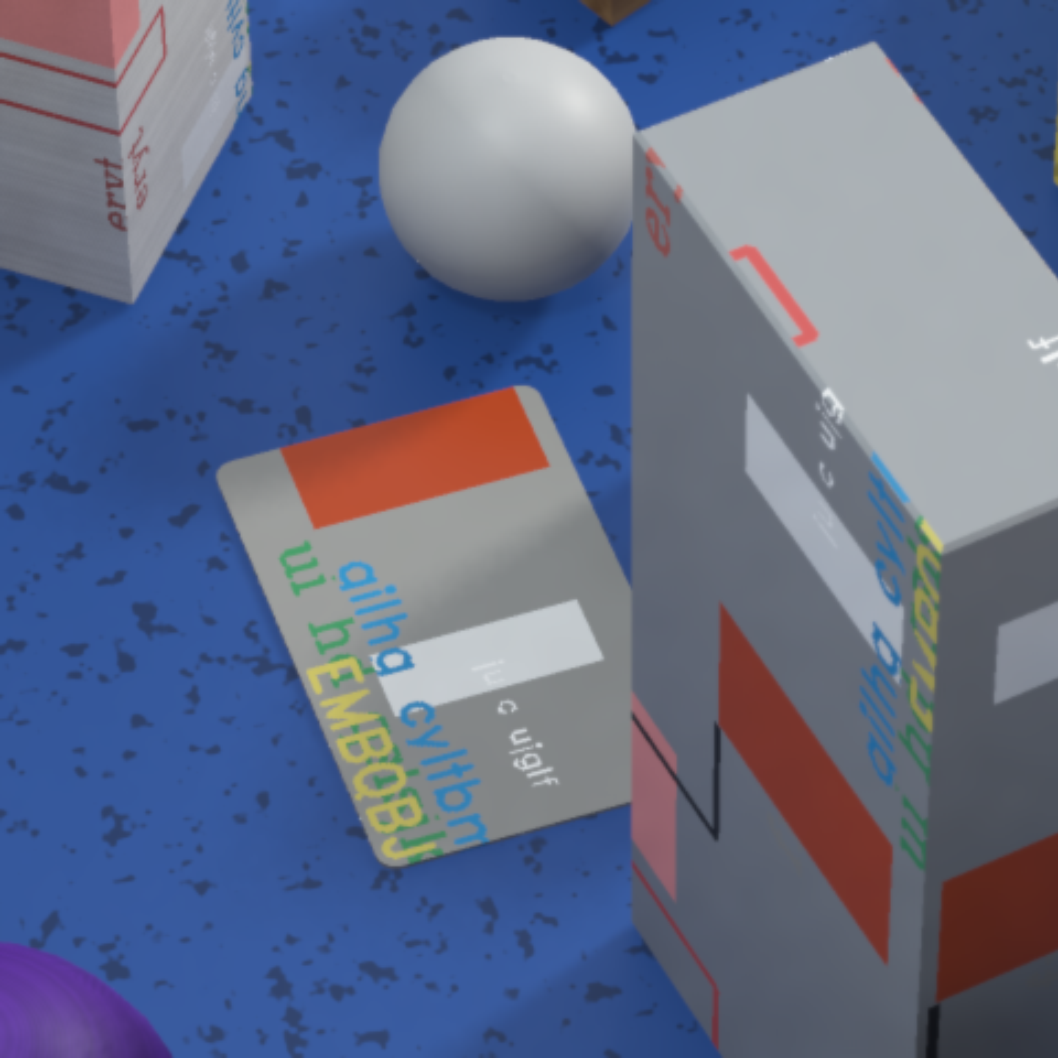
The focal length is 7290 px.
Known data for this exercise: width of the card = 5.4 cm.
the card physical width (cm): 5.4
